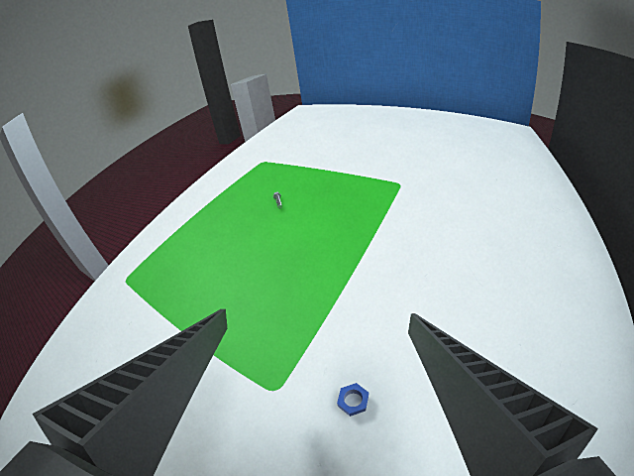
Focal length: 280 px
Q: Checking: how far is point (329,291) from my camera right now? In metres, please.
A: 0.24 m
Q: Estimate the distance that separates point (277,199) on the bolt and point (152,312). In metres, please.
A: 0.201 m
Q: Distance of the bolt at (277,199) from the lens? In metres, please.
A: 0.346 m
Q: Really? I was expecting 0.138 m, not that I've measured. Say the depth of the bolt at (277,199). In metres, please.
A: 0.346 m
